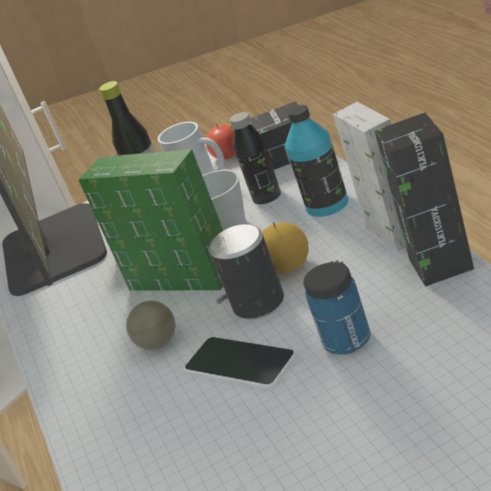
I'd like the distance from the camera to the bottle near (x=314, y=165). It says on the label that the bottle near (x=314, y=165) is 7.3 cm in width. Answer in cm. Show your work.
Actual span ≈ 7.3 cm (your figure)
Edges: (292, 167), (334, 153)
Span in pixels = √((334 - 292)² + (167 - 153)²) = 44 px
Focal length ≈ 980 px
Depth = focal length · actual span / span in pixels = 980 · 7.3 / 44 = 162.6 cm
